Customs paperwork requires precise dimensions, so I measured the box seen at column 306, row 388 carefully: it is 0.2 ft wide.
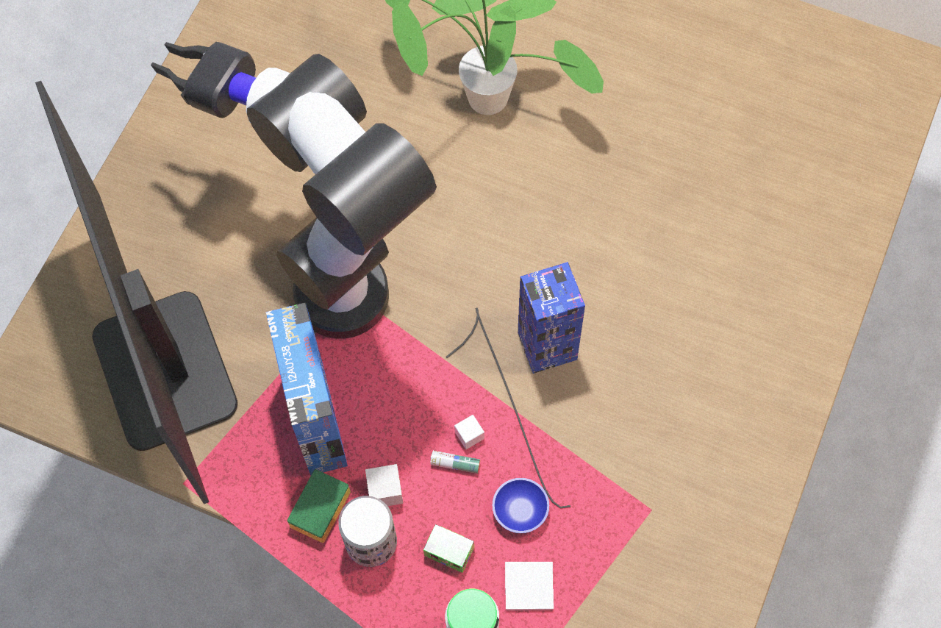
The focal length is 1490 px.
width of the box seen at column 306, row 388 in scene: 0.2 ft.
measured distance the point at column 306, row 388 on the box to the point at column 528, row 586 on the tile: 1.5 ft.
